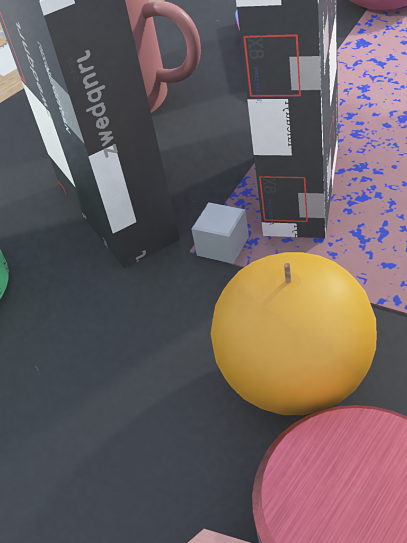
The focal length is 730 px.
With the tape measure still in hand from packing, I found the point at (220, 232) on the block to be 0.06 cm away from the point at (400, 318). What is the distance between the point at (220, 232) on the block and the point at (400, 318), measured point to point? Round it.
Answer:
About 11 cm, going by the photo. Is 0.06 cm a typo?
